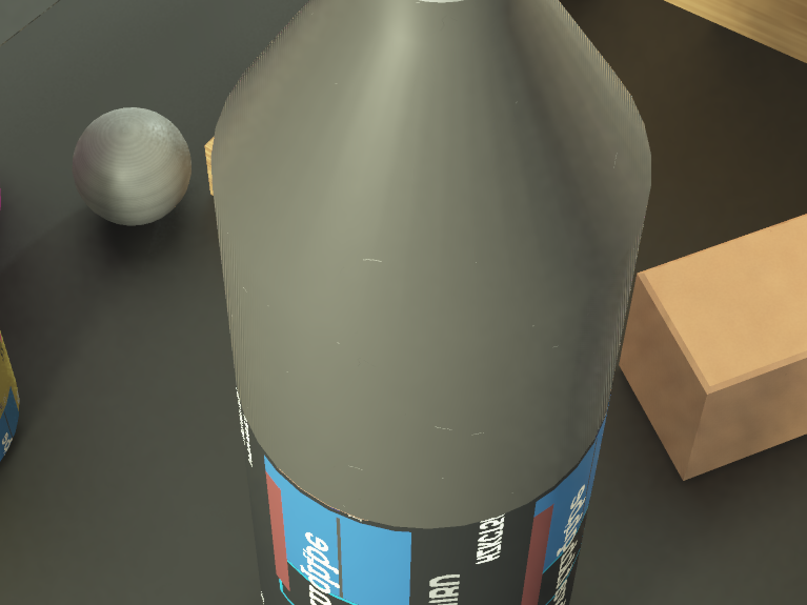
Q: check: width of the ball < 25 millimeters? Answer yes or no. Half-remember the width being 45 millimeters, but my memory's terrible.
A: no
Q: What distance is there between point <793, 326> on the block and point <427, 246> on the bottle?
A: about 247 millimeters
